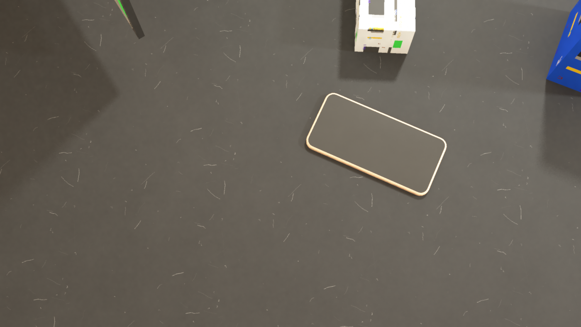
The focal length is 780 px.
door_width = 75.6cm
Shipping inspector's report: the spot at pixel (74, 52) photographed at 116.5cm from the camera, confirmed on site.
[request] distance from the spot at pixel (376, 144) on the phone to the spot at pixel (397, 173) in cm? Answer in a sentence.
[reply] Going straight from the spot at pixel (376, 144) on the phone to the spot at pixel (397, 173) covers 5.2 centimeters.
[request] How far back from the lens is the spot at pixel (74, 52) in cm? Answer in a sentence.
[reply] The spot at pixel (74, 52) is at a depth of 116.5 centimeters.
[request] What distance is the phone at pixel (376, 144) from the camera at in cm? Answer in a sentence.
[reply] Measured from the camera, the phone at pixel (376, 144) is 111.6 centimeters away.
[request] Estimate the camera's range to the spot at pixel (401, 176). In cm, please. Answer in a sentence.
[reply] The camera sees the spot at pixel (401, 176) at a depth of 110.3 centimeters.
